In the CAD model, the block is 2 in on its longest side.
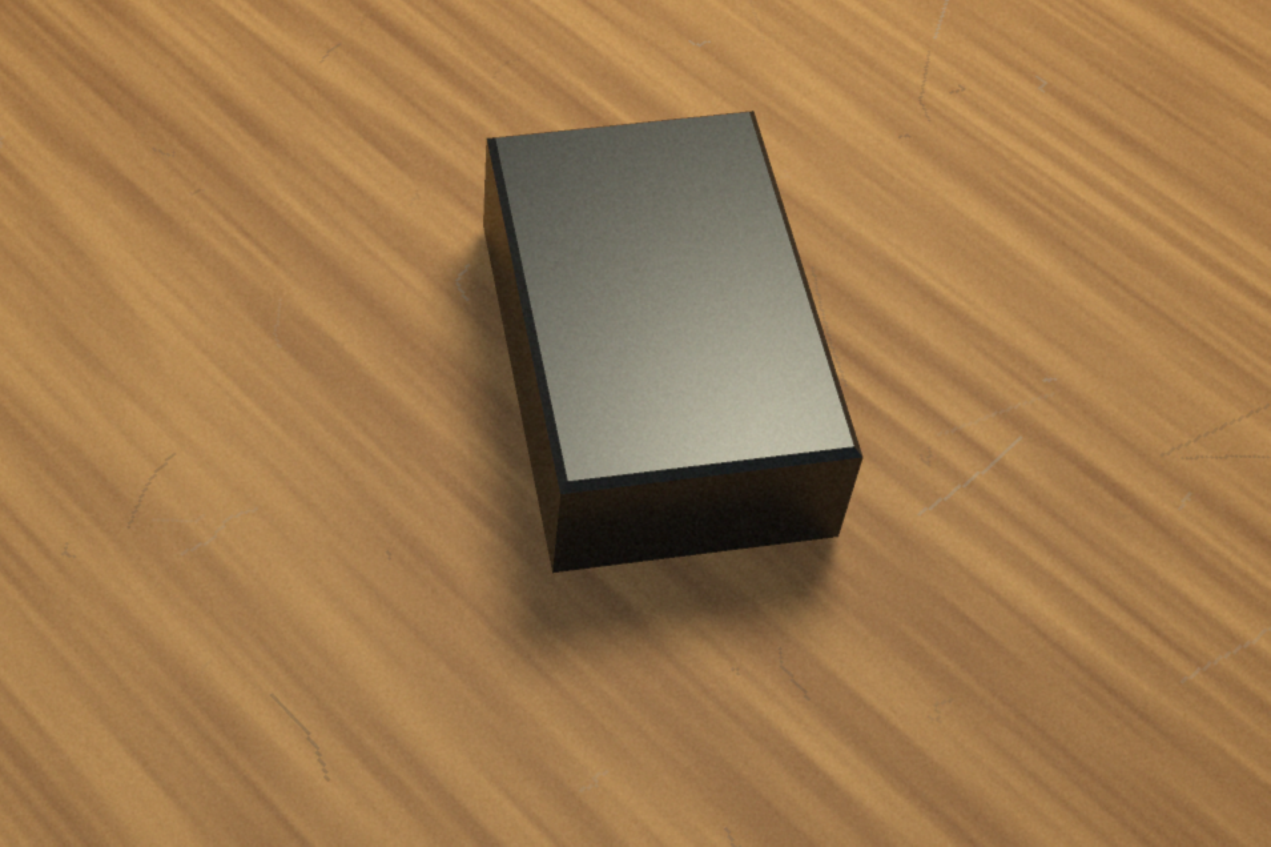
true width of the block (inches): 1.4
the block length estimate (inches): 2
